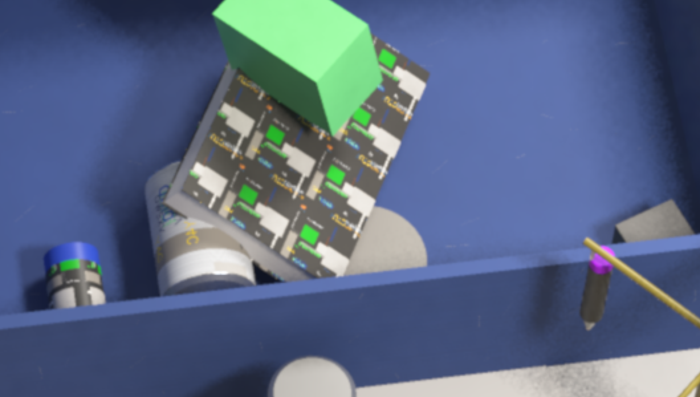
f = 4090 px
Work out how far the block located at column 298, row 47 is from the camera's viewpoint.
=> It's about 3.12 m away.
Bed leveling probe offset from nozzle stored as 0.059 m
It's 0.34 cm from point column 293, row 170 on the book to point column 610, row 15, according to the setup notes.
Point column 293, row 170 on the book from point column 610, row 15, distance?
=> Roughly 0.34 m. The 0.34 cm figure must have the wrong number or unit.
